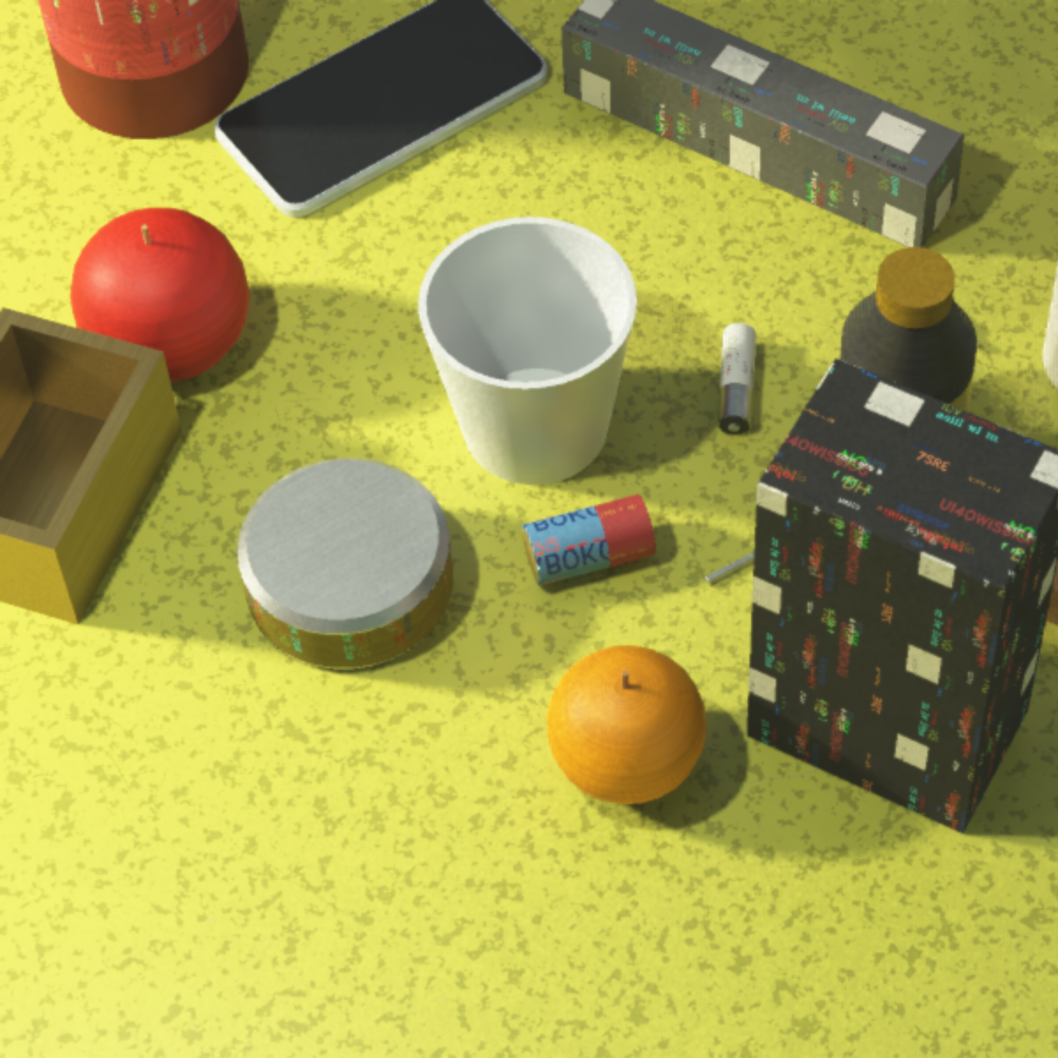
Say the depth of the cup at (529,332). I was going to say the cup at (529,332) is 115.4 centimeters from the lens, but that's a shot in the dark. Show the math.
True size ≈ 8.2 cm
Opposite edges: (444, 382), (634, 311)
Size in the image = √((634 − 444)² + (382 − 311)²) = 203 px
Focal length ≈ 2920 px
Depth = focal length × true size ÷ size in the image = 2920 × 8.2 ÷ 203 = 118.0 cm
